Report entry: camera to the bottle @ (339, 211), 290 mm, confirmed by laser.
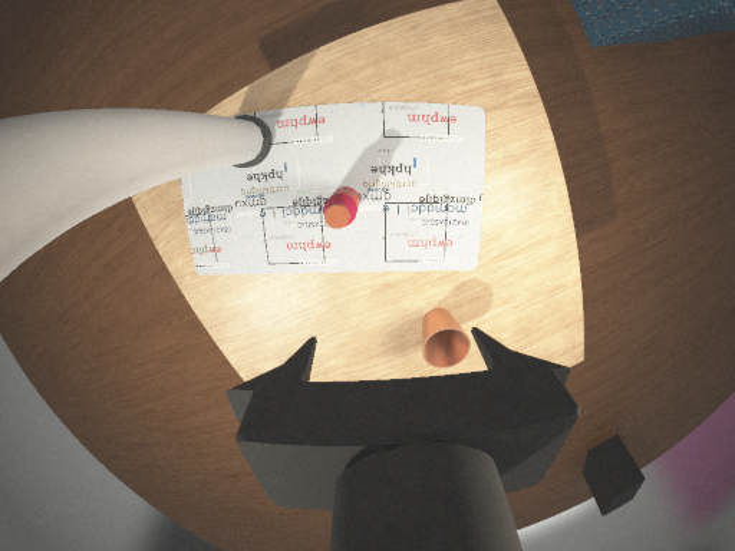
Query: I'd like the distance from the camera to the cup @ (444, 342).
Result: 449 mm from the camera.
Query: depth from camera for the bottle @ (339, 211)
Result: It's 290 mm.
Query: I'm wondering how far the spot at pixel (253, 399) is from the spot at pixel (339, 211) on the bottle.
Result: It comes to 241 mm.
